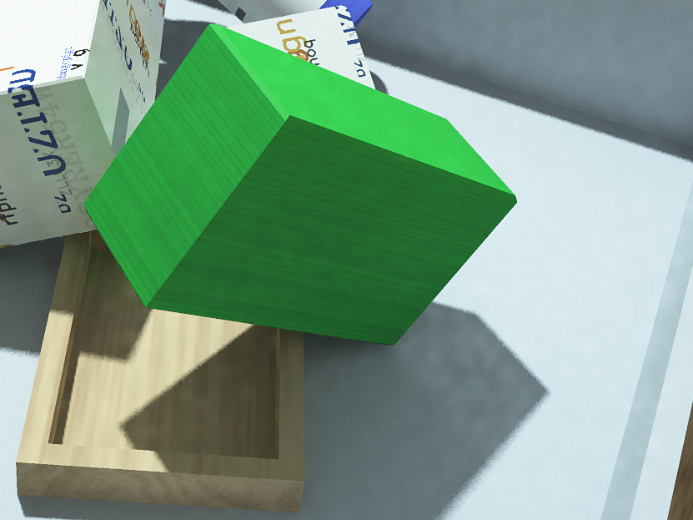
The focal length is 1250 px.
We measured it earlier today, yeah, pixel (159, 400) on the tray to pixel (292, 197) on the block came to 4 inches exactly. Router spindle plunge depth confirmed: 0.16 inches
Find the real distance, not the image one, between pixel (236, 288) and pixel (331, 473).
roughly 3 inches
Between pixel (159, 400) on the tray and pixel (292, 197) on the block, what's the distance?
4 inches
